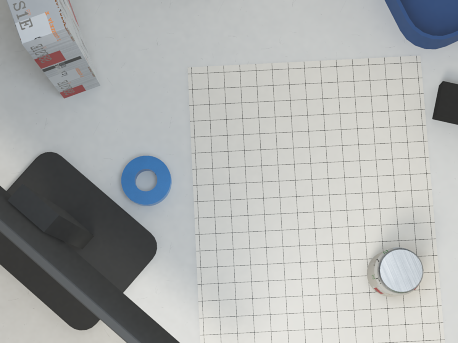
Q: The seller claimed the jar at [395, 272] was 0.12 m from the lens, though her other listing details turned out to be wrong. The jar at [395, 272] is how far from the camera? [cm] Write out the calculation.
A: Real size ≈ 6.1 cm
Opposite edges: (387, 249), (402, 295)
Size in pixels = sqrt((402 - 387)^2 + (295 - 249)^2) = 48 px
Focal length ≈ 930 px
Distance = focal length * real size / size in pixels = 930 * 6.1 / 48 = 118.2 cm
